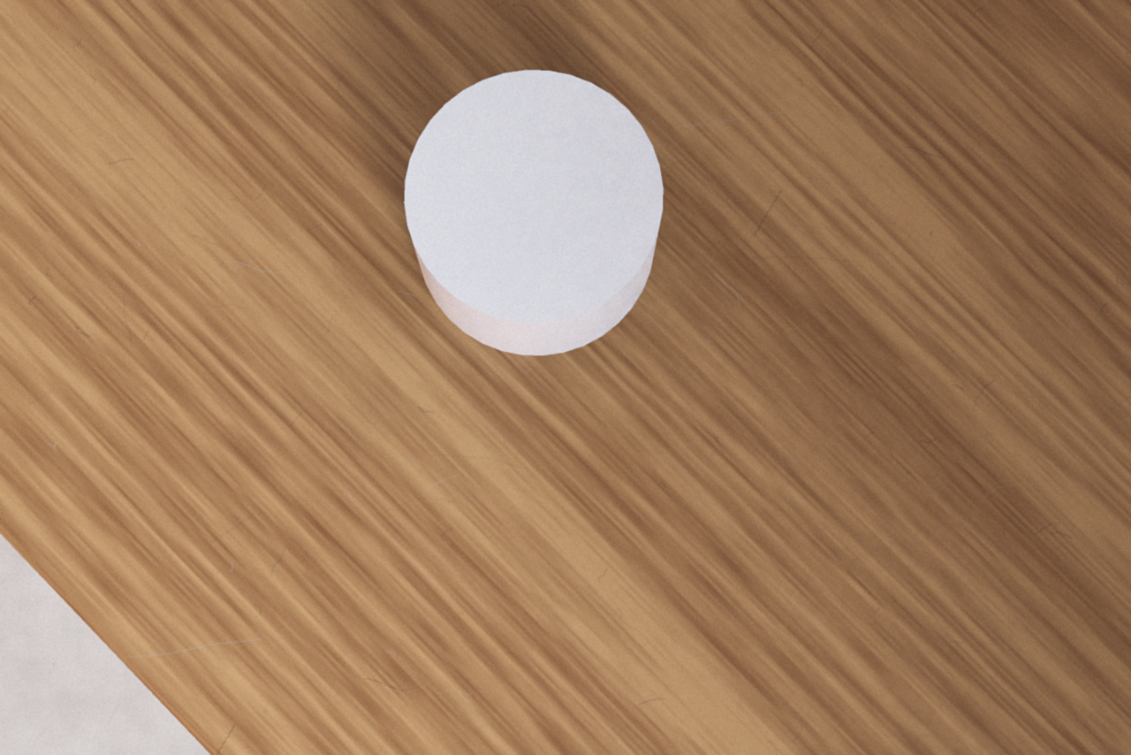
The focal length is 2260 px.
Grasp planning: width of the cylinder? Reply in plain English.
I'd estimate 5.4 cm.
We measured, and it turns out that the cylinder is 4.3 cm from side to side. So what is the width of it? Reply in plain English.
The answer is 4.3 cm.
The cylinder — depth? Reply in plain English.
It's 37.8 cm away.
